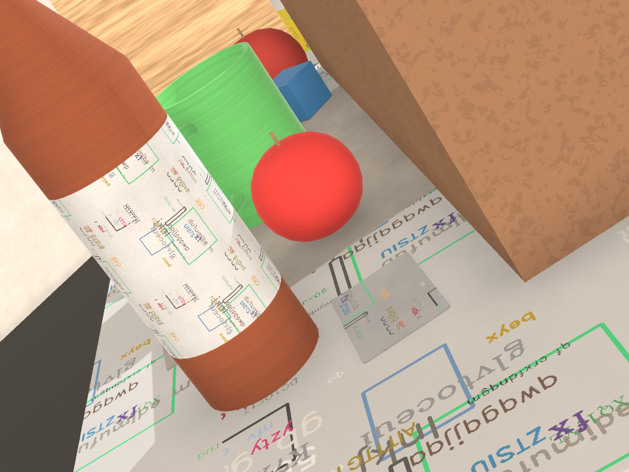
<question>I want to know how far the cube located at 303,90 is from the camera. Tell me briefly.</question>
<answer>About 94.1 centimetres from the camera.</answer>
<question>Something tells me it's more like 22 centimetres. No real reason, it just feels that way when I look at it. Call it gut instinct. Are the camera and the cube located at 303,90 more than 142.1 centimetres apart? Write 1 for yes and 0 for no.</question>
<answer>0</answer>
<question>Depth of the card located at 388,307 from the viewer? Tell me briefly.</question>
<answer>57.6 centimetres.</answer>
